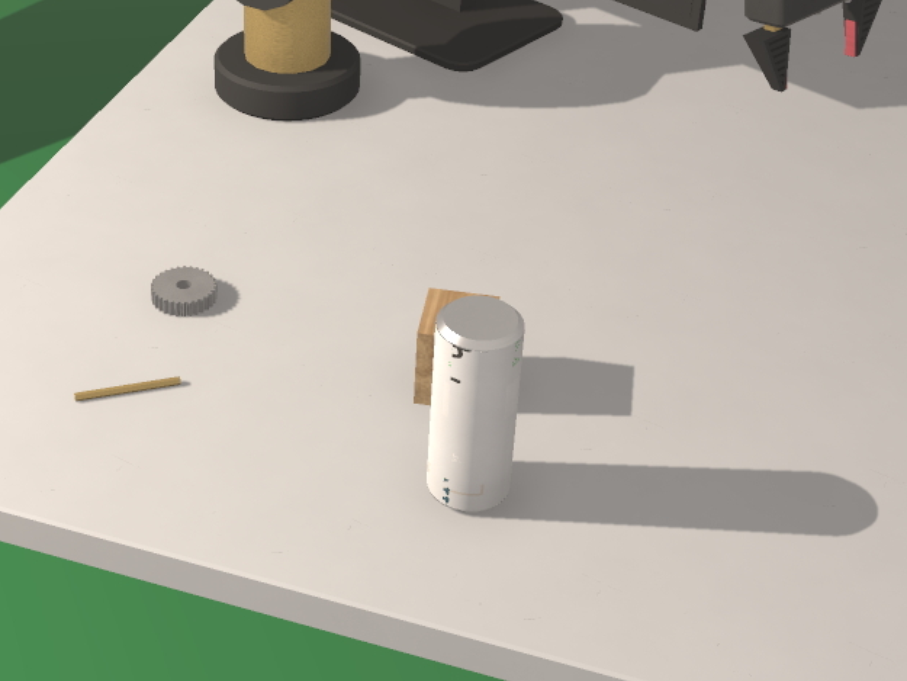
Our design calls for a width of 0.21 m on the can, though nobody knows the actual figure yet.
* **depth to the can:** 0.937 m
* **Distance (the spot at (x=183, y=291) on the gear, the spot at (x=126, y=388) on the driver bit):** 0.108 m
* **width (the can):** 0.051 m
